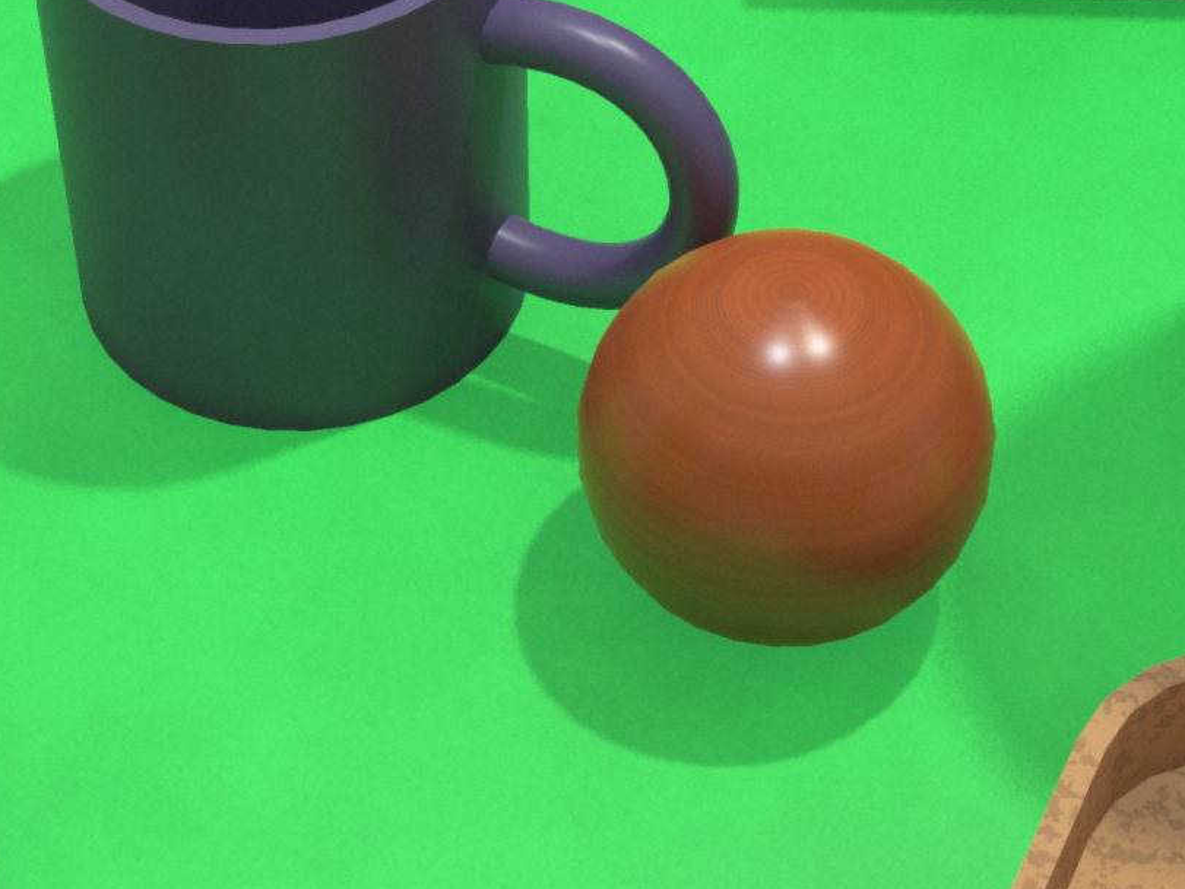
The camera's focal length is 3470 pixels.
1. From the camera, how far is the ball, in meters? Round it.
0.44
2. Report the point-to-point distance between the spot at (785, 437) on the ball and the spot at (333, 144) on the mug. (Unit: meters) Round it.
0.08
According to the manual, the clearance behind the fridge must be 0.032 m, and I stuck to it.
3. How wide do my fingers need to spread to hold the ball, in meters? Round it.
0.06
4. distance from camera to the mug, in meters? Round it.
0.47
